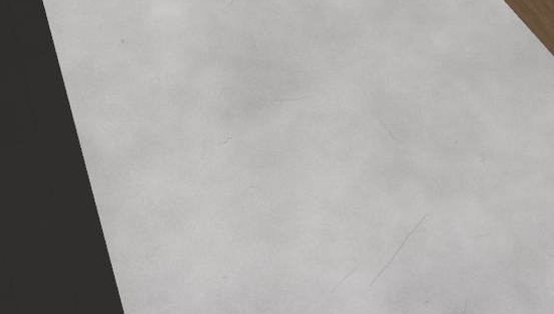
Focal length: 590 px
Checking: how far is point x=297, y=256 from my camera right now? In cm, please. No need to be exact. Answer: 23 cm
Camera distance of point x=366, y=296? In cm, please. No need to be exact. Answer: 22 cm
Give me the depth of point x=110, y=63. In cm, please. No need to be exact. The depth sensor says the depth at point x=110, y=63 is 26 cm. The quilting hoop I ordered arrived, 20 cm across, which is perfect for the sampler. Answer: 26 cm
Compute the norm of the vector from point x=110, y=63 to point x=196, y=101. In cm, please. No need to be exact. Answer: 4 cm
